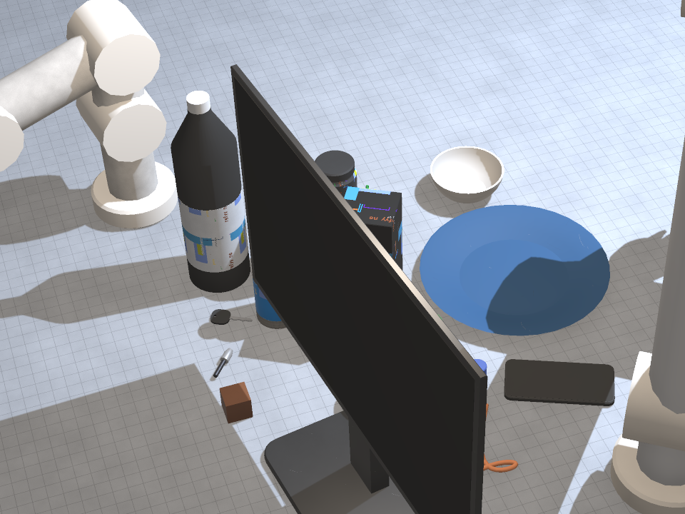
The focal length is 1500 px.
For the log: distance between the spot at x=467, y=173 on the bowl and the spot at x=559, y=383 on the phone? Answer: 0.44 m
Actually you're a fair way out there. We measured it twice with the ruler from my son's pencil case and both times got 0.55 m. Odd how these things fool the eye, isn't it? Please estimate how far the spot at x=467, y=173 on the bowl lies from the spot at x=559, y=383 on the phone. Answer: 0.55 m
